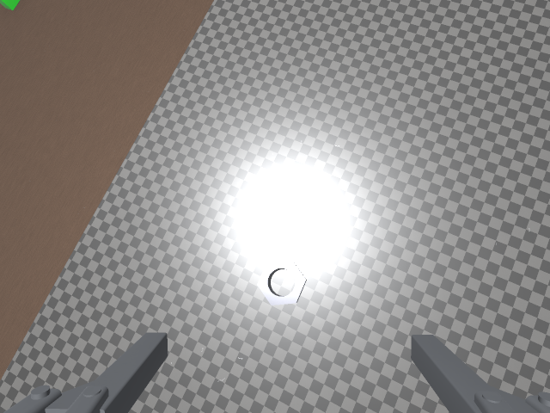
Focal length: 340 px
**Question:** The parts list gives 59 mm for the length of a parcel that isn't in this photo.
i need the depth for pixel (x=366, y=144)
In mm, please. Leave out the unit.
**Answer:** 291

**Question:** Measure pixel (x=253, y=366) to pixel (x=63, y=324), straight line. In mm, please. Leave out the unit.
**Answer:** 165

